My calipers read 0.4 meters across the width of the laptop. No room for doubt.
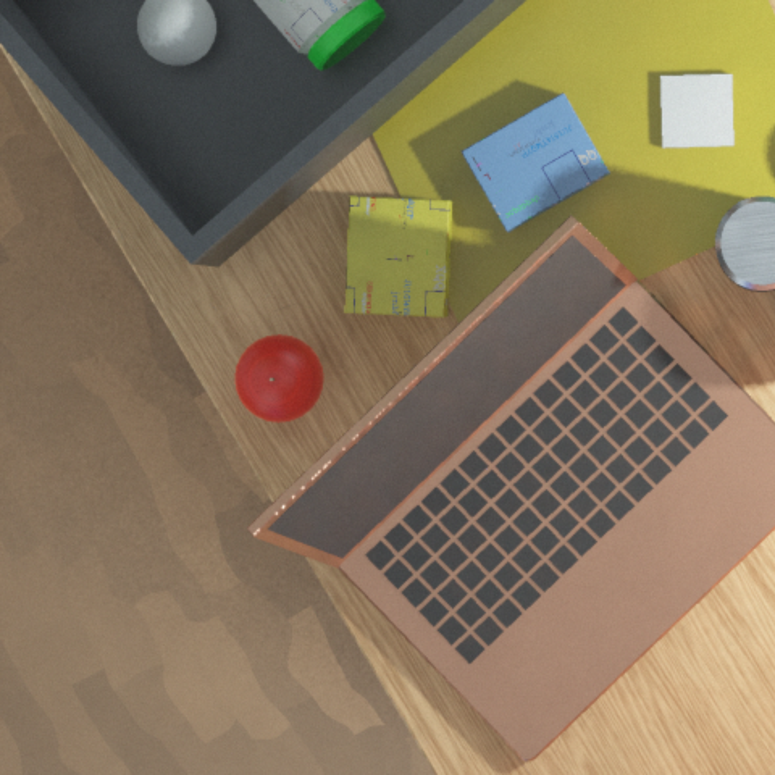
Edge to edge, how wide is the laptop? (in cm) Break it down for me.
True size = 40.0 cm (given)
No estimate is needed, so the answer is 40.0 cm.
